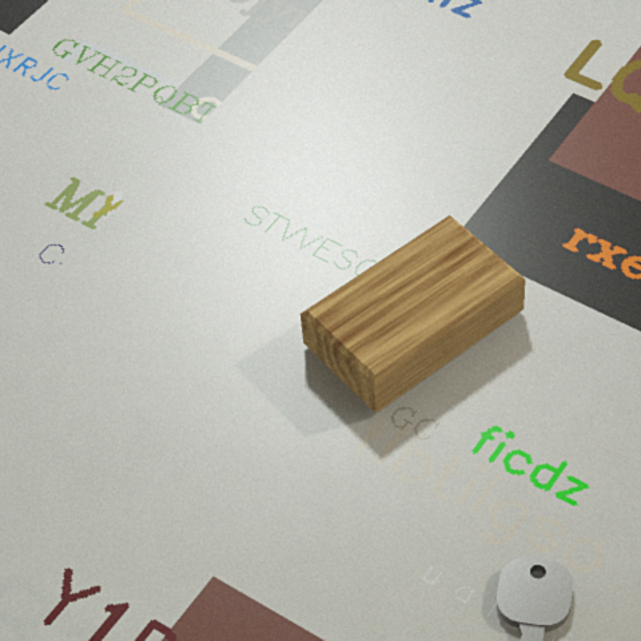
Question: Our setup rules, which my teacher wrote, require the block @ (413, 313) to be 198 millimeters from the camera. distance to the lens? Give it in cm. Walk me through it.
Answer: Actual size ≈ 3.3 cm
Opposite edges: (379, 261), (449, 360)
Size in pixels = sqrt((449 - 379)^2 + (360 - 261)^2) = 121 px
Focal length ≈ 1720 px
Depth = focal length * actual size / size in pixels = 1720 * 3.3 / 121 = 46.9 cm
